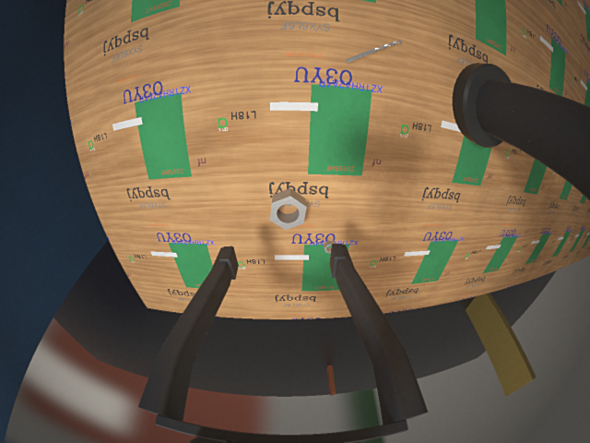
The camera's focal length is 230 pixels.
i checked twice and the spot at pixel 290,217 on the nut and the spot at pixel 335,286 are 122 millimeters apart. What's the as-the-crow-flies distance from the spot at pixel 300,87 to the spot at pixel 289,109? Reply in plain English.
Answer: I get 20 millimeters.
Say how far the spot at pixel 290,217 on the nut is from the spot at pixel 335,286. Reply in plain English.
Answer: It's 122 millimeters.
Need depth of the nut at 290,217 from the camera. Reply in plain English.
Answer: 214 millimeters.
